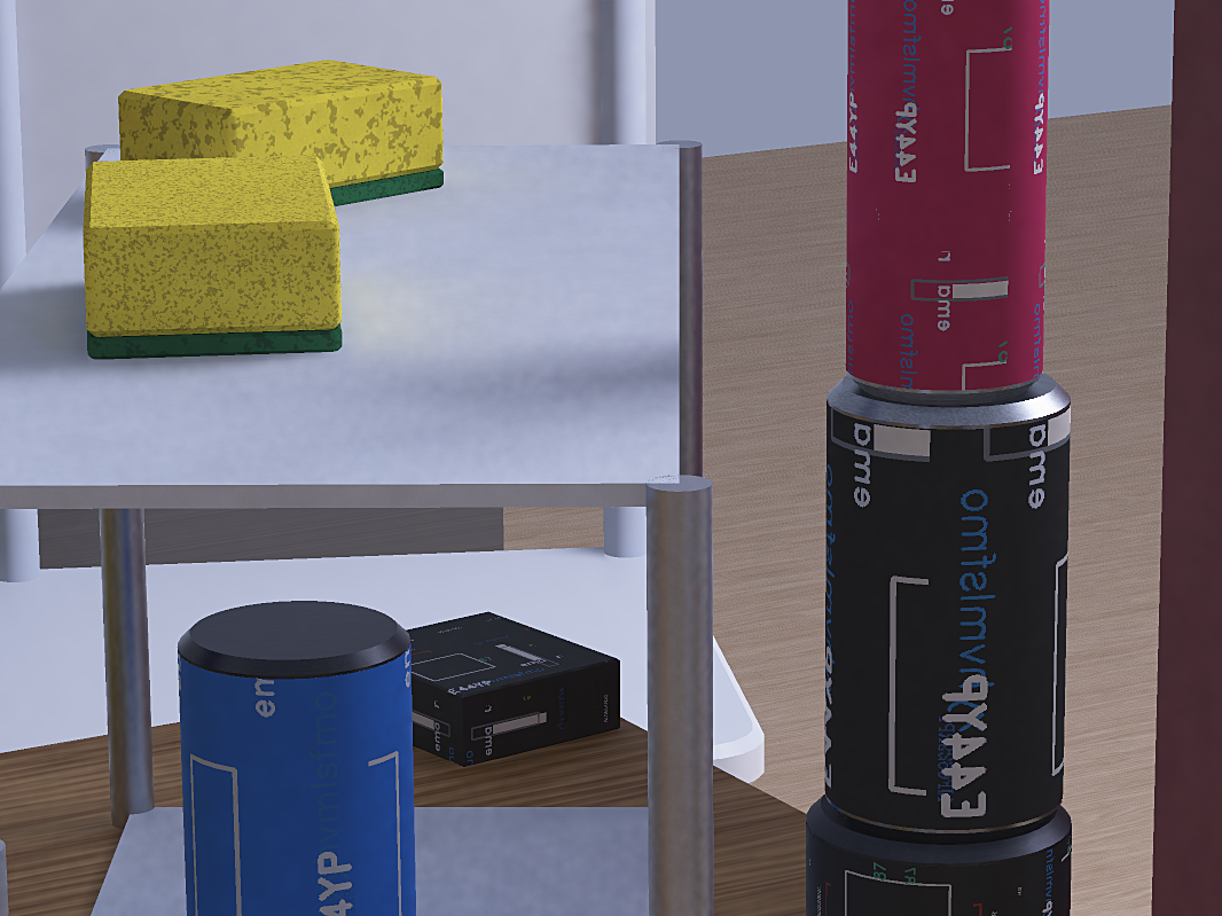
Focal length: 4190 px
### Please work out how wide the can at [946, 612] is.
2.6 inches.

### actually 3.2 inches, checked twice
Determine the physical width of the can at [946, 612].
3.2 inches.

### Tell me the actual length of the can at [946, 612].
5.9 inches.

